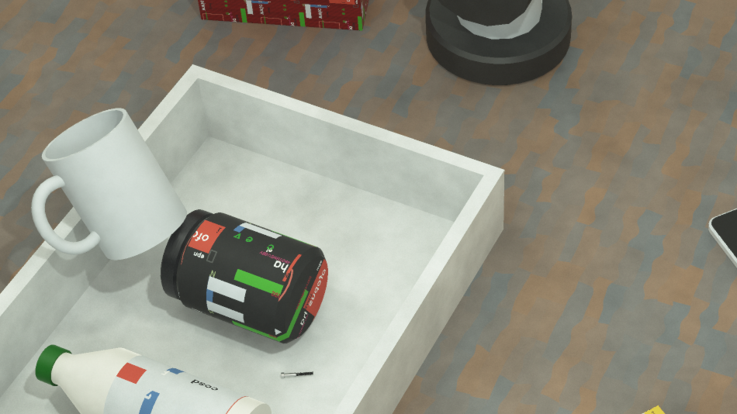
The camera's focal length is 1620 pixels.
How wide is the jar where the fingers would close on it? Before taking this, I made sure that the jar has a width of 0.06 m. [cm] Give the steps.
Physical span = 6.0 cm (as stated)
No estimate is needed, so the answer is 6.0 cm.
